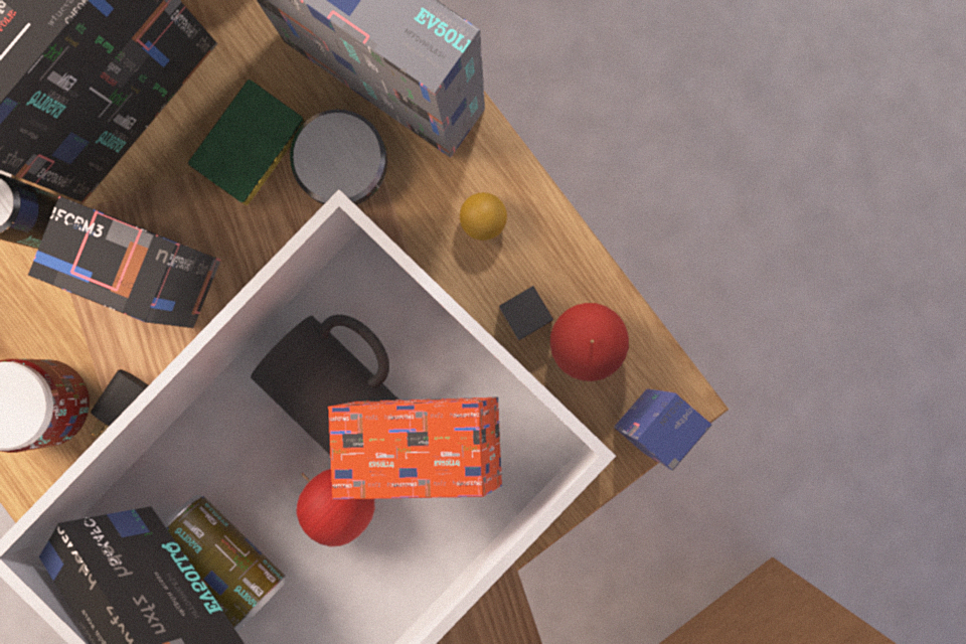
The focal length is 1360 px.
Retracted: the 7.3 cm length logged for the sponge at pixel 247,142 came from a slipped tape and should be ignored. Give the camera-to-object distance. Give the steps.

Actual size ≈ 9.3 cm
Endpoints: (217, 184), (278, 99)
Size in pixels = sqrt((278 - 217)^2 + (184 - 99)^2) = 105 px
Distance = focal length * actual size / size in pixels = 1360 * 9.3 / 105 = 120.5 cm
